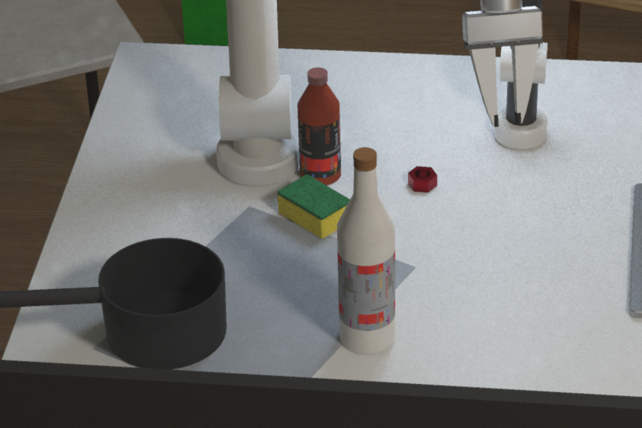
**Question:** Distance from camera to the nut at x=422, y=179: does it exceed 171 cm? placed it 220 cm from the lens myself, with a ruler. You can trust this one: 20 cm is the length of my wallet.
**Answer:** Yes.

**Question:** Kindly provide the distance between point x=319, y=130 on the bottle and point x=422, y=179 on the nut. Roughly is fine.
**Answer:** Approximately 13 cm.

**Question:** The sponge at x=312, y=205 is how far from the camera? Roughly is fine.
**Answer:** Approximately 214 cm.

